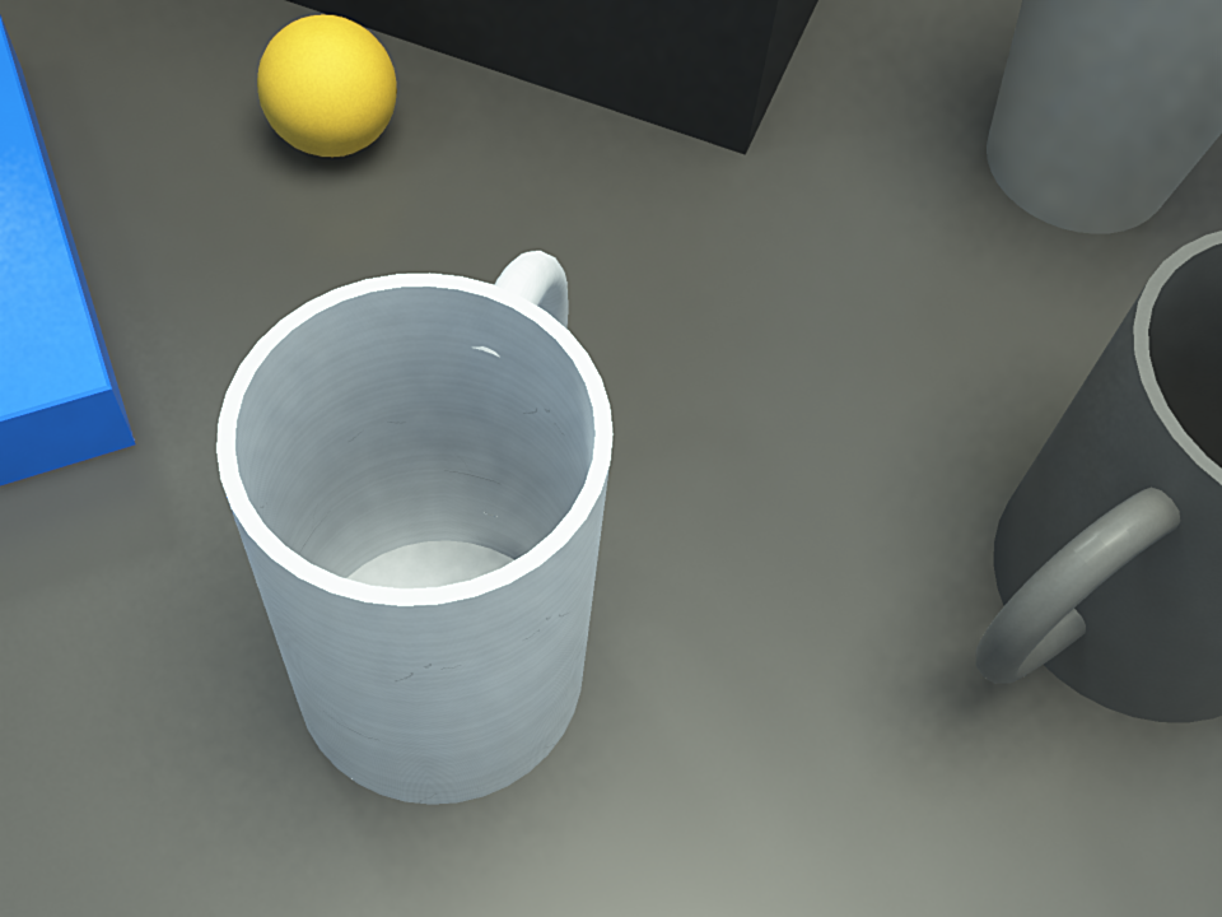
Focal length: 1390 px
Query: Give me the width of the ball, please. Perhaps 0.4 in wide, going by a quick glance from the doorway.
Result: Roughly 1.5 in.
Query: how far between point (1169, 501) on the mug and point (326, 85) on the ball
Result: Roughly 9.7 in.
